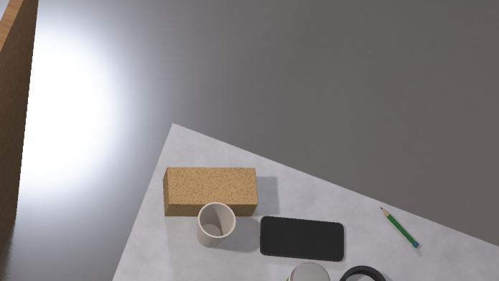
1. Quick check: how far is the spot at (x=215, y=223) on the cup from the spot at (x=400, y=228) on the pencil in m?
0.36 m
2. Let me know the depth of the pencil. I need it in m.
2.74 m
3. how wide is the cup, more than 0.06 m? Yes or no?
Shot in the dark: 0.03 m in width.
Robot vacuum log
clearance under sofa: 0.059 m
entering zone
Yes
